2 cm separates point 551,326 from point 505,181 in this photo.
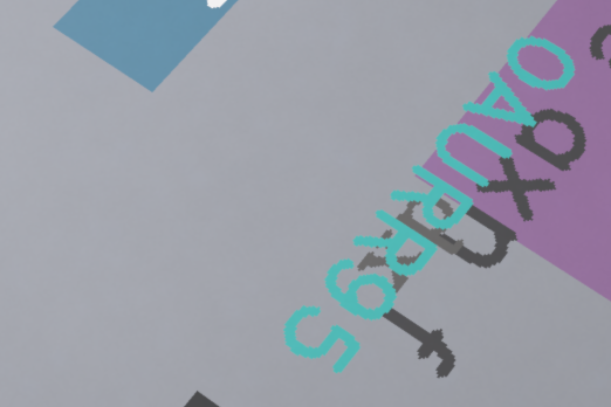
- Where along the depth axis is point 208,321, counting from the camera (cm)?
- ~19.9 cm
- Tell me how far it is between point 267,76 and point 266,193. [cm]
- ~1.7 cm
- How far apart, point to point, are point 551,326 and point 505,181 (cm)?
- 2 cm
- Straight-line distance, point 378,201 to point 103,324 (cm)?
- ~3.6 cm
